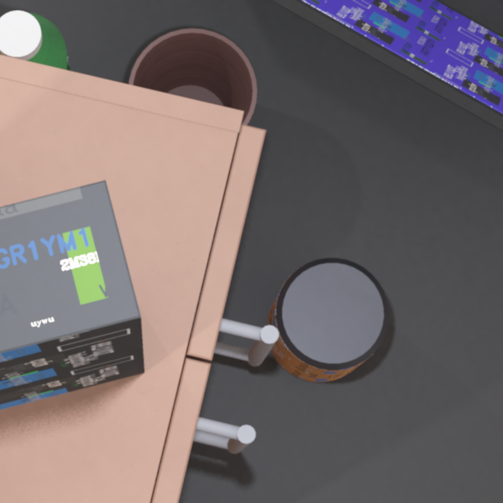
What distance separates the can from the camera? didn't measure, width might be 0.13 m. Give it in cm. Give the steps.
True span ≈ 7.3 cm
Opposite edges: (278, 293), (377, 348)
Span in pixels = √((377 − 278)² + (348 − 293)²) = 113 px
Focal length ≈ 1860 px
Distance from the camera = focal length × true span / span in pixels = 1860 × 7.3 / 113 = 120.2 cm
